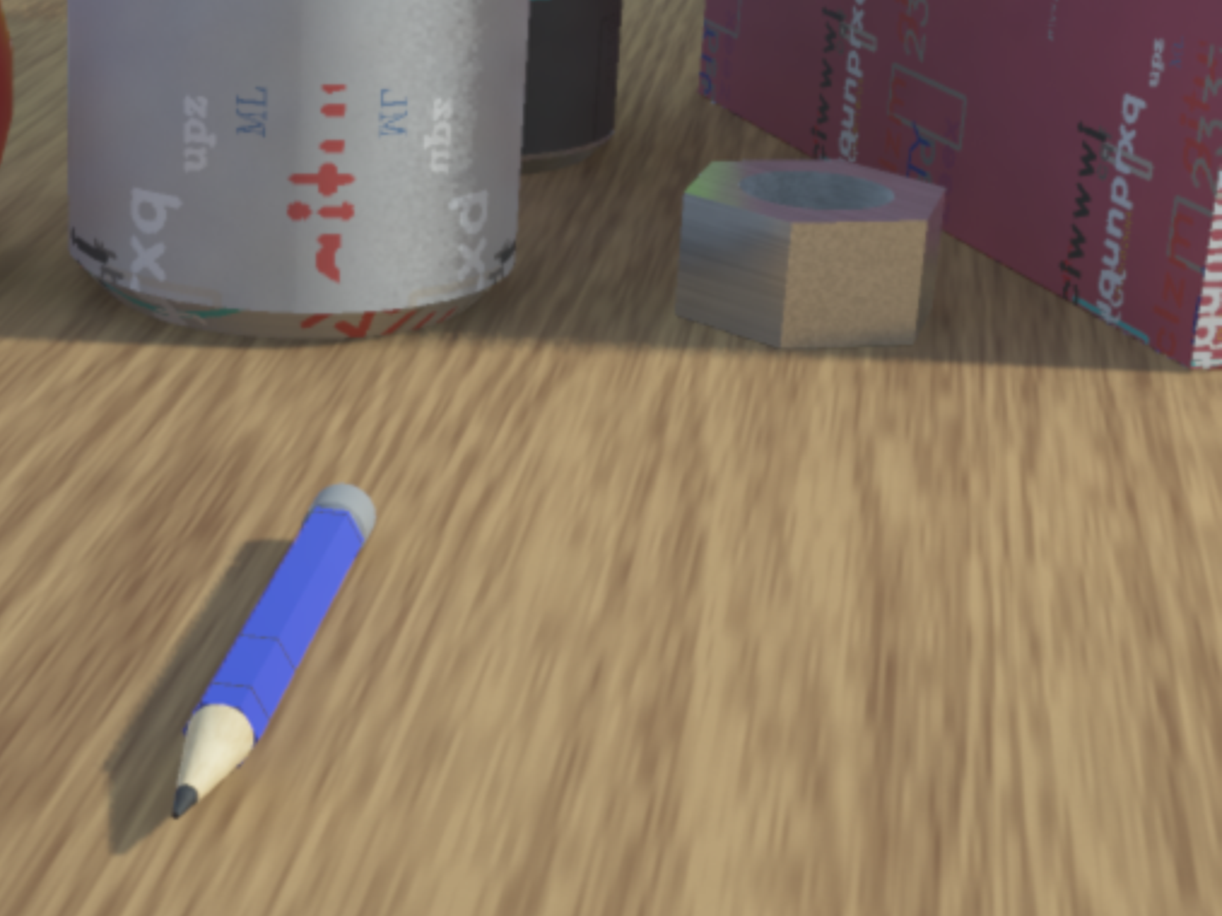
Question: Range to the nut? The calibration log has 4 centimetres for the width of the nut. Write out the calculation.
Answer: True size ≈ 4.0 cm (as stated)
Endpoints: (680, 244), (937, 264)
Apparent size = √((937 − 680)² + (264 − 244)²) = 258 px
Focal length ≈ 2920 px
Depth = focal length × true size / apparent size = 2920 × 4.0 / 258 = 45.3 cm
